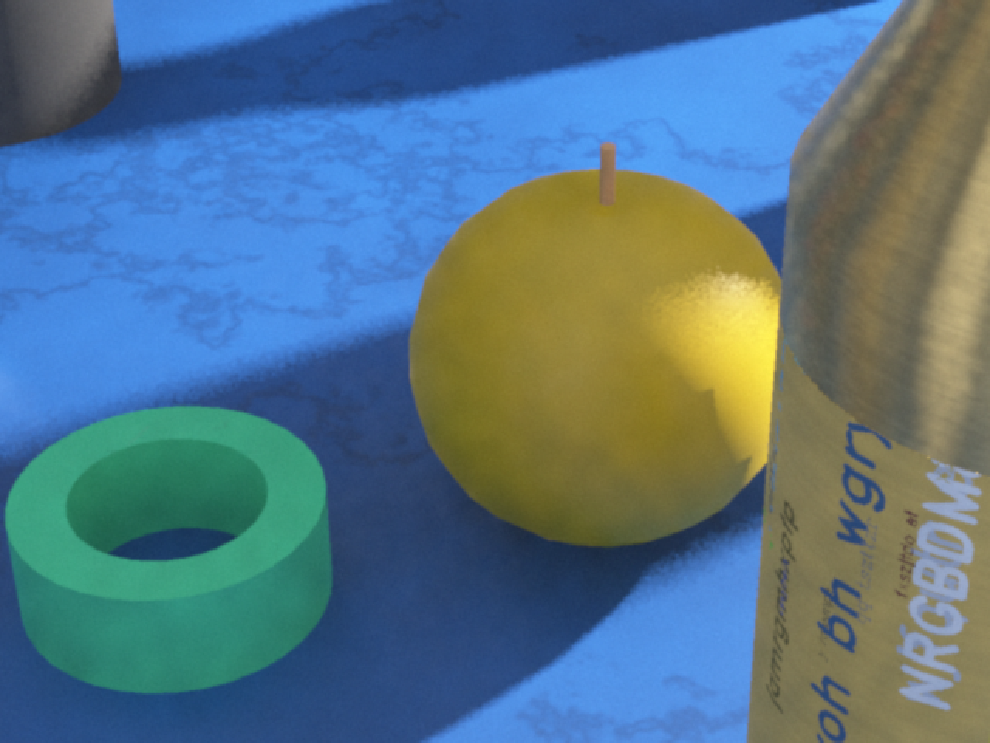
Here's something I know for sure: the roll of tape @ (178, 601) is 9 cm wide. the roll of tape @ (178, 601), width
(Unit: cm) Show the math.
Physical size ~ 9.0 cm (from the question)
There's nothing to calculate: the width is 9.0 cm.
